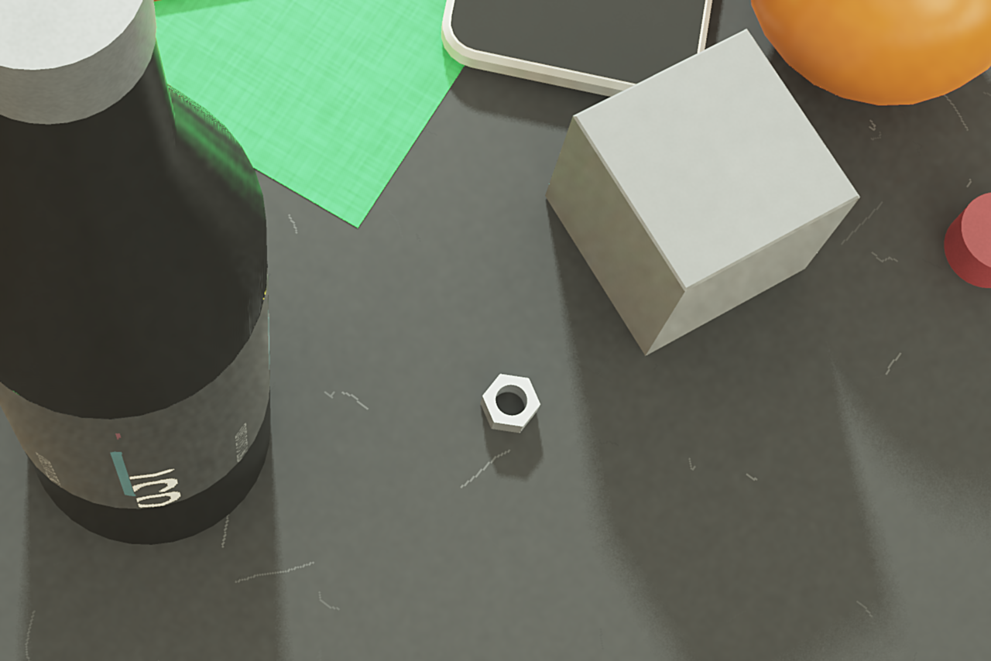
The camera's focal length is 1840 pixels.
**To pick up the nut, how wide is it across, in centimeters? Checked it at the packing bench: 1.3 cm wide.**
1.3 cm.

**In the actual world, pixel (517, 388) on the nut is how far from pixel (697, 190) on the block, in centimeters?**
7 cm.

